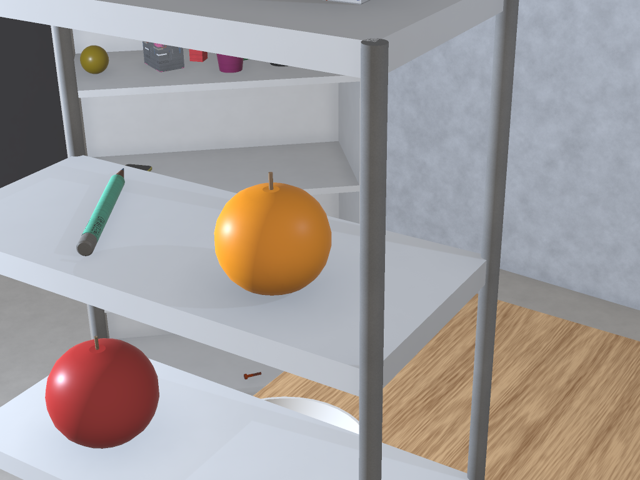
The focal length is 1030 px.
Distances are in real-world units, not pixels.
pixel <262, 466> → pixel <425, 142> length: 269.9 cm.
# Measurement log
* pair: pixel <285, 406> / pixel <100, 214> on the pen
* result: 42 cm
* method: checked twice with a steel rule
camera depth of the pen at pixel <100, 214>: 68.5 cm.
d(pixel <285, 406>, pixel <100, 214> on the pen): 42 cm.
